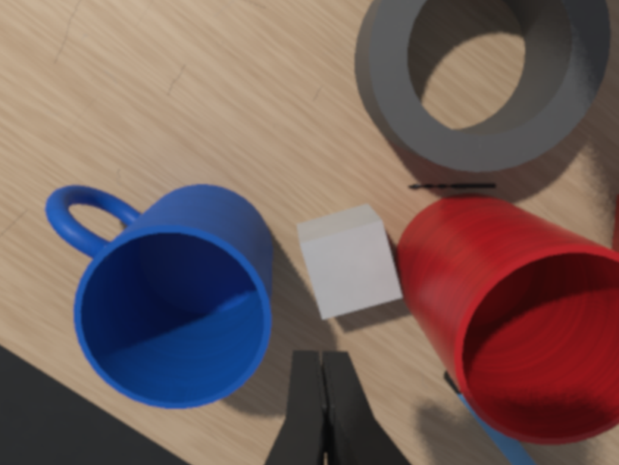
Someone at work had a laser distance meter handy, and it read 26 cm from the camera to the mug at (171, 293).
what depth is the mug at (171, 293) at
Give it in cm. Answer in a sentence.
It's 26 cm away.
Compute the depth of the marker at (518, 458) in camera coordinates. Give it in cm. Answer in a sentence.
The depth is 28.7 cm.
